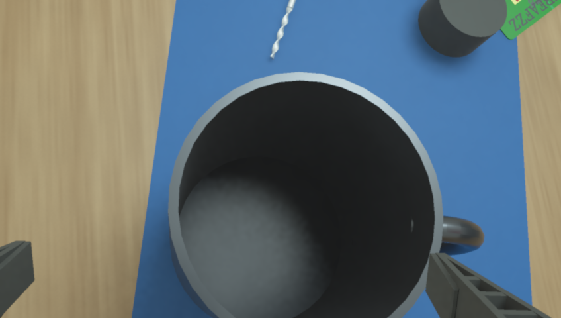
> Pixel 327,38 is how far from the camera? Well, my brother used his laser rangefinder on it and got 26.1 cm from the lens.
26.1 cm.
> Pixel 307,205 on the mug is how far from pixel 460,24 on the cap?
11.5 cm.
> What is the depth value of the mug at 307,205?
23.4 cm.
